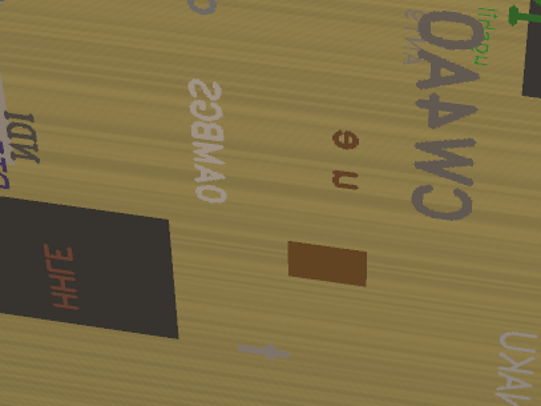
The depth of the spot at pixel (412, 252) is 16 inches.
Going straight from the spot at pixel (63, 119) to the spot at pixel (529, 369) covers 5 inches.
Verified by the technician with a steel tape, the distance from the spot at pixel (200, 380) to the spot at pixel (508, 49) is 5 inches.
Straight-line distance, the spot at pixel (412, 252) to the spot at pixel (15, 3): 4 inches.
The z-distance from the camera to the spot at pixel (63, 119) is 15 inches.
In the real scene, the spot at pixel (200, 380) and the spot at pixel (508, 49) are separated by 5 inches, point to point.
